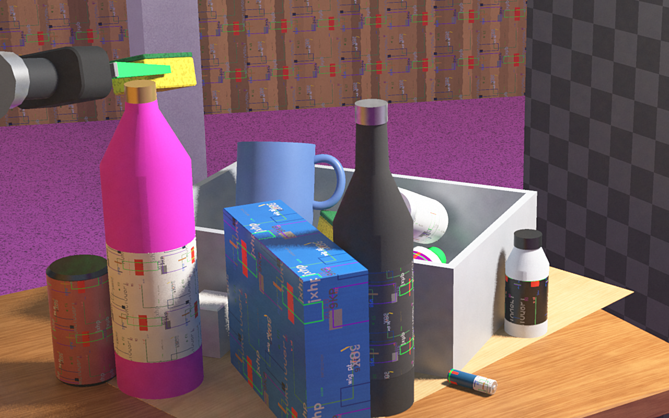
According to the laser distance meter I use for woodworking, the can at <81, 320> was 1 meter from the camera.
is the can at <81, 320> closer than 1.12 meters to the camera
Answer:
Yes
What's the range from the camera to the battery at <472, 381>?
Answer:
~1 meter
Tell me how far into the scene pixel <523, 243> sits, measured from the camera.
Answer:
~1.06 meters
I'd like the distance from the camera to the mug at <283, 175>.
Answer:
~1.14 meters
